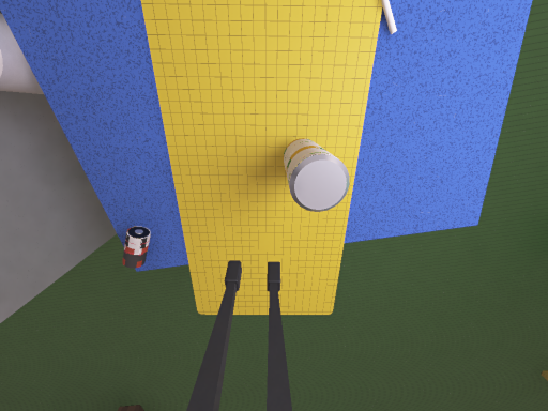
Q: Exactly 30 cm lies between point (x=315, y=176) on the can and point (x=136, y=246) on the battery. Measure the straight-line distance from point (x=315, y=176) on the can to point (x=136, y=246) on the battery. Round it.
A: 30 cm
